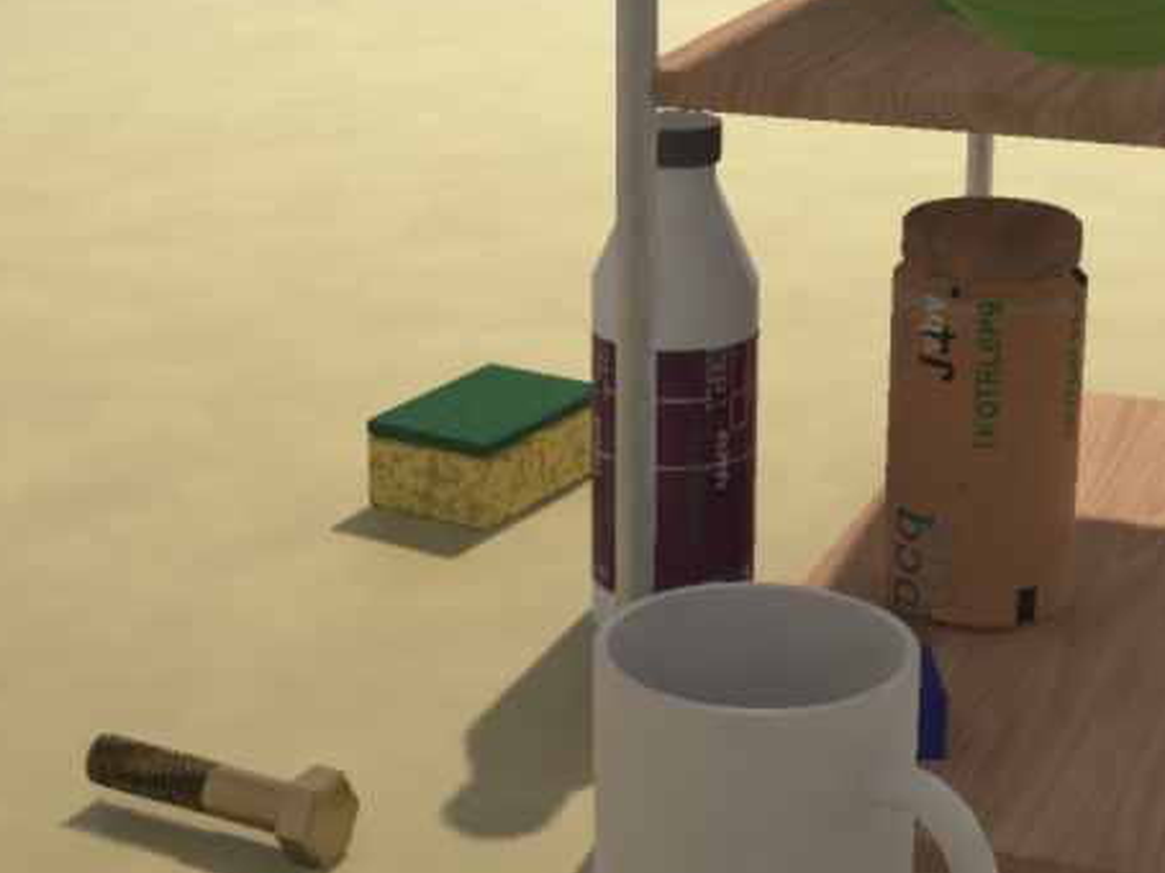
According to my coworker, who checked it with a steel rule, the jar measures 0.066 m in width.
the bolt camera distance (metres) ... 0.793
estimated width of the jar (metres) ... 0.066
